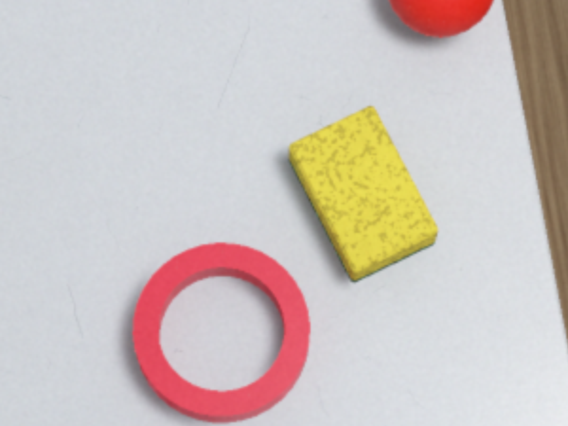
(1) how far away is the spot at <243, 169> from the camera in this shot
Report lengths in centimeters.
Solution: Approx. 165 centimetres.
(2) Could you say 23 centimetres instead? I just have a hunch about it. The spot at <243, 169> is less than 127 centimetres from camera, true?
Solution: No.
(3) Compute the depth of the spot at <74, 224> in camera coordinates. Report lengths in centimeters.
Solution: Approx. 164 centimetres.
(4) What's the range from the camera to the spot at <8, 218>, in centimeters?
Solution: Approx. 164 centimetres.
